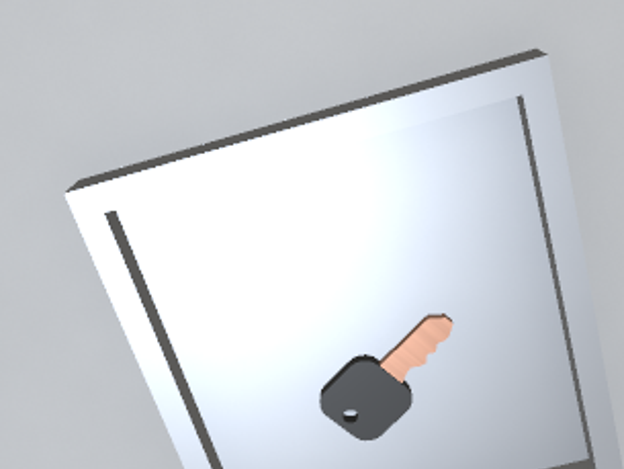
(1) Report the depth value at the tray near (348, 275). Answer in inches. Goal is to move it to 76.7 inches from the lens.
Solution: 7.6 inches
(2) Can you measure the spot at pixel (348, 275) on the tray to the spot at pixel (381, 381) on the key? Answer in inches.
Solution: 1.2 inches
